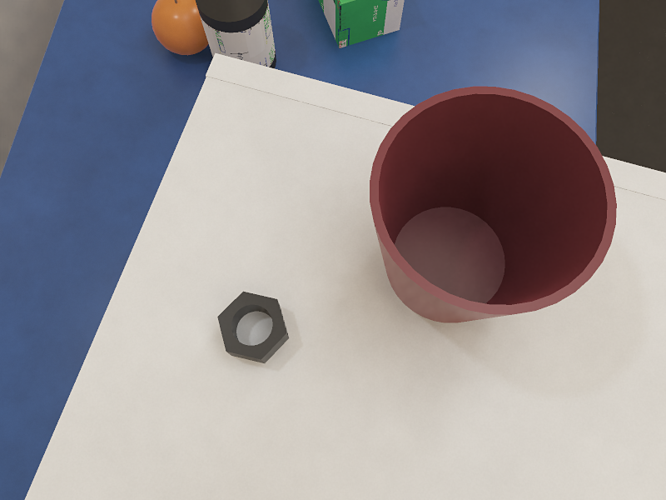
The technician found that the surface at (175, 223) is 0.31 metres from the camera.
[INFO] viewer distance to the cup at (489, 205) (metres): 0.293
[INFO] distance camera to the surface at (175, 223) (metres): 0.31
